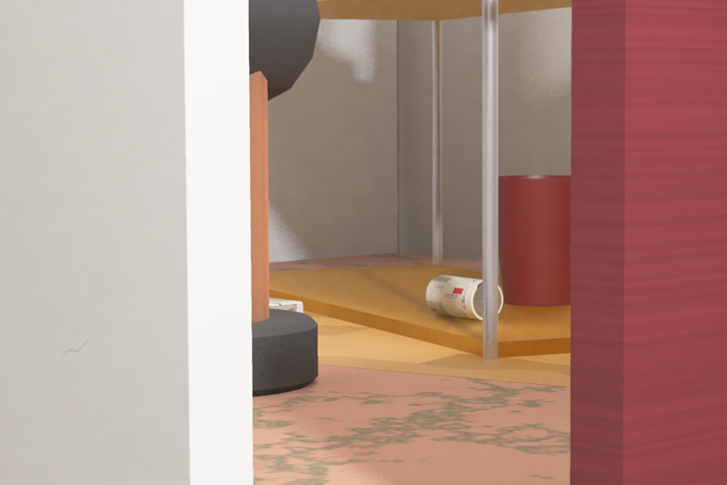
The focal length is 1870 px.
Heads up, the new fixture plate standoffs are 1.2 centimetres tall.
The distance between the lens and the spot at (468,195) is 184.6 centimetres.
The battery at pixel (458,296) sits 120.9 centimetres from the camera.
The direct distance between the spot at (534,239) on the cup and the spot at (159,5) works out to 83.4 centimetres.
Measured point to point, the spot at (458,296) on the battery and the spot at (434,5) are 27.1 centimetres apart.
